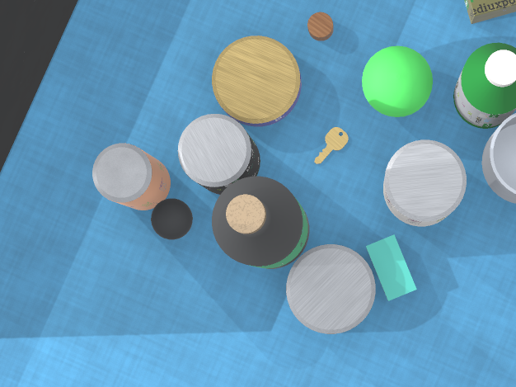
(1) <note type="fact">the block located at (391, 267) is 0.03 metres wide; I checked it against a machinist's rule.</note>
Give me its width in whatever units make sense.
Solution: 0.03 metres
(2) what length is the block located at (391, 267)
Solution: around 0.06 metres
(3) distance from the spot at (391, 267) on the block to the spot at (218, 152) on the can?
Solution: around 0.22 metres
